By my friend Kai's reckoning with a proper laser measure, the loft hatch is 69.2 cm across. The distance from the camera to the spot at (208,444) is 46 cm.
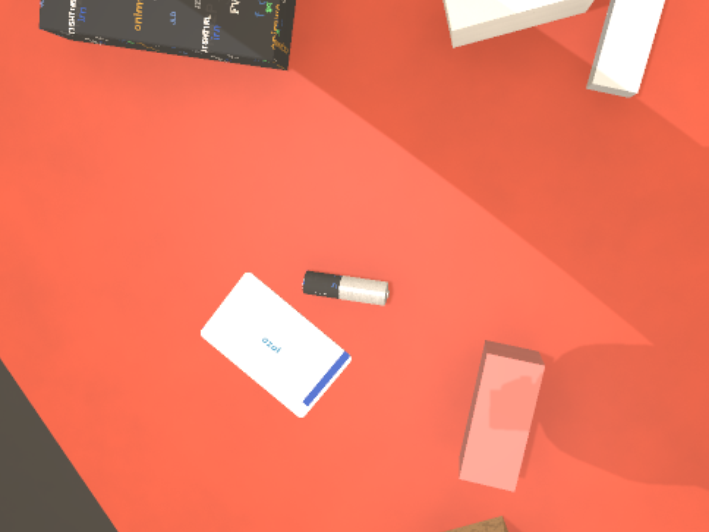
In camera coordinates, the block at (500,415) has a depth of 38.3 cm.
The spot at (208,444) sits 46 cm from the camera.
